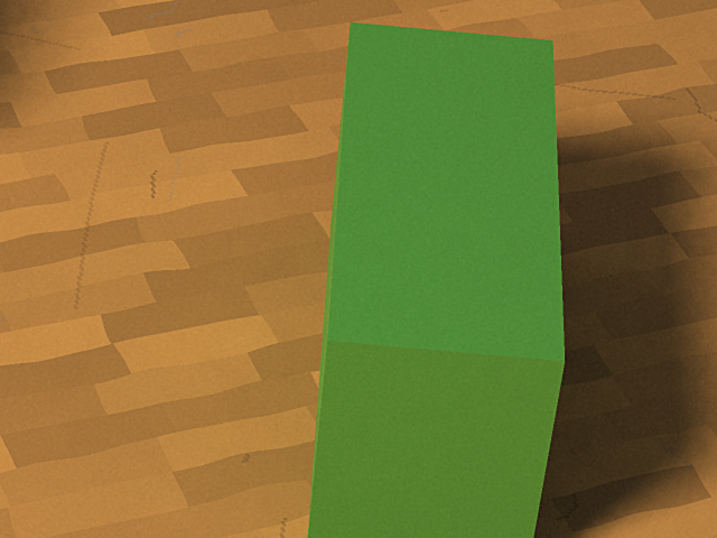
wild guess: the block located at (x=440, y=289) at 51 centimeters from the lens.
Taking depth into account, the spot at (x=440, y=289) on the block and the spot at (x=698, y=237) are 12.2 centimeters apart.
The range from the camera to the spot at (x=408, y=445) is 47.1 centimeters.
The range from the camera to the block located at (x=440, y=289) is 47 centimeters.
